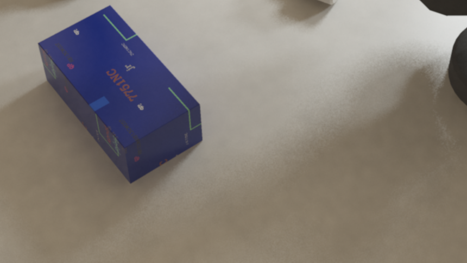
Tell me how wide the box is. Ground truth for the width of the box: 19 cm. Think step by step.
Real size ≈ 19.0 cm, as given
So the width is 19.0 cm.
